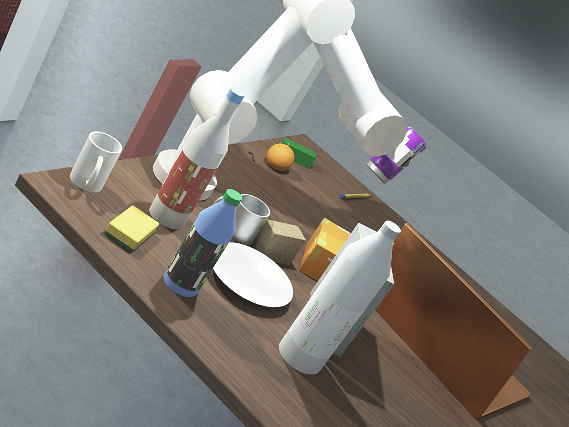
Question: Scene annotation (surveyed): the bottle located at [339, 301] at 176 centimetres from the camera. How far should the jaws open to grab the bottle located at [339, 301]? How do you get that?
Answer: Depth ≈ 176.0 cm, as given
Edges: (323, 280), (364, 310)
Apparent size = √((364 - 323)² + (310 - 280)²) = 51 px
Focal length ≈ 900 px
True size = depth · apparent size / focal length = 176.0 · 51 / 900 = 10.0 cm
